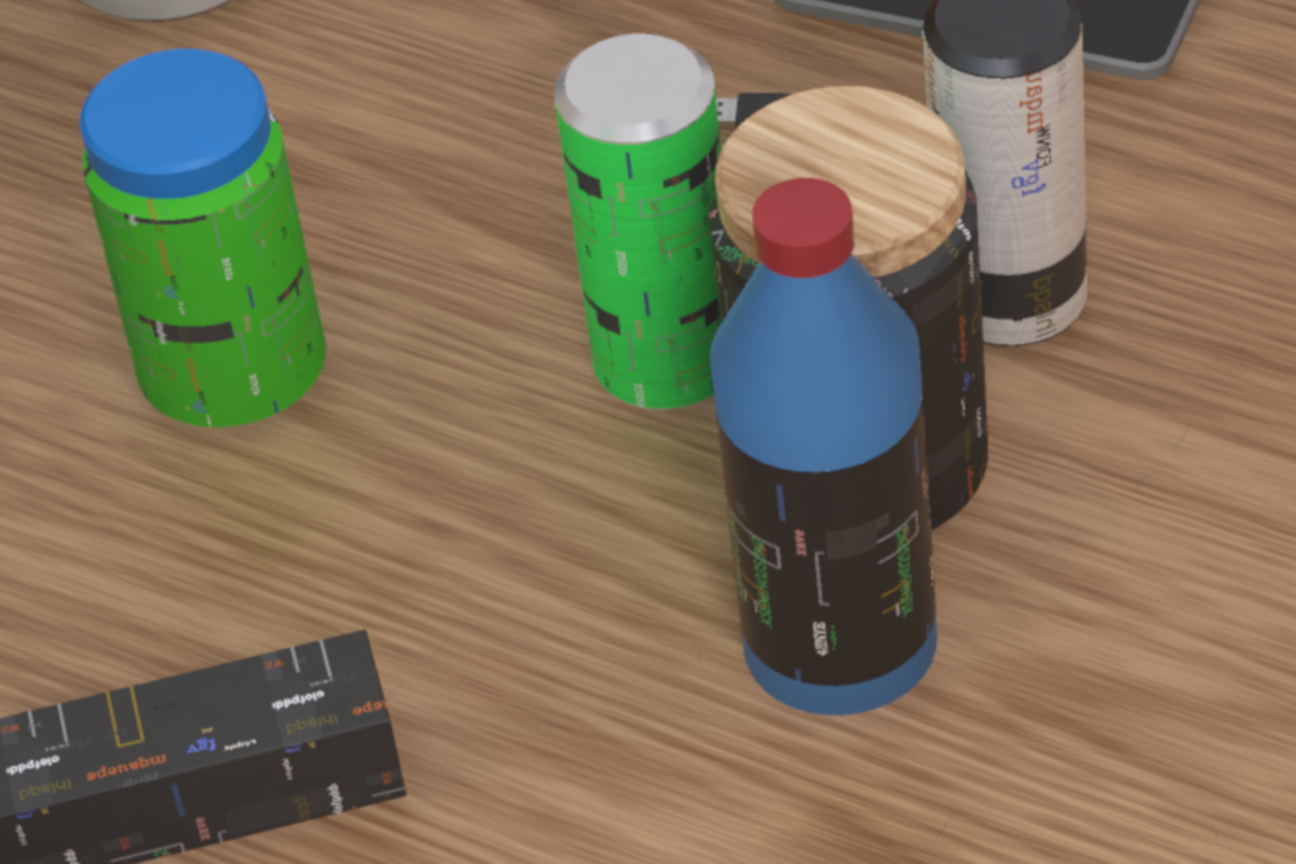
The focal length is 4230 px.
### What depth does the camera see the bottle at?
Approximately 129 cm.

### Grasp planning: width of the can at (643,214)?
Approximately 5 cm.

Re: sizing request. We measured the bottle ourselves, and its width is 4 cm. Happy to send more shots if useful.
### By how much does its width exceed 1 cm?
3 cm.

